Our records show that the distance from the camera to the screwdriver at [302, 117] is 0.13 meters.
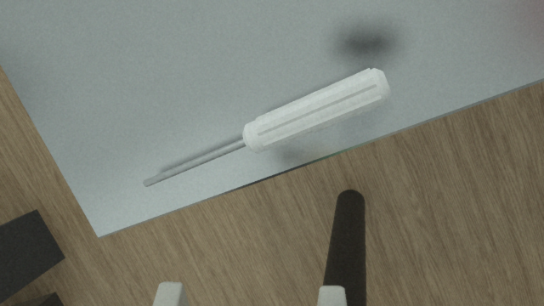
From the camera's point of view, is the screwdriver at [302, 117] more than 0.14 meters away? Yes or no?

no

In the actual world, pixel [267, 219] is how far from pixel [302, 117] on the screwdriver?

It comes to 0.83 meters.

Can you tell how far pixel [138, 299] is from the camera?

1.13 meters from the camera.

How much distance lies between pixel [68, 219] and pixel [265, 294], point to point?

It comes to 0.66 meters.

